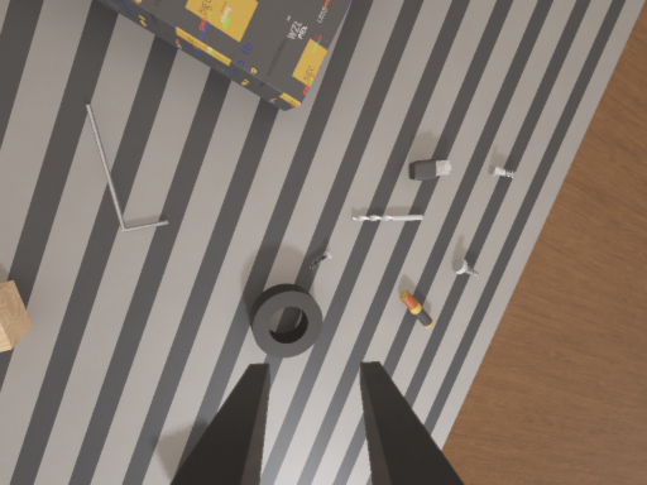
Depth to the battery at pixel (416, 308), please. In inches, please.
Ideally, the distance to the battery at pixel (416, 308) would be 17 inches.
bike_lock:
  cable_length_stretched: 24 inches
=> 14 inches
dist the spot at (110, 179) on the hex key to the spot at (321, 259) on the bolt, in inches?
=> 6.4 inches
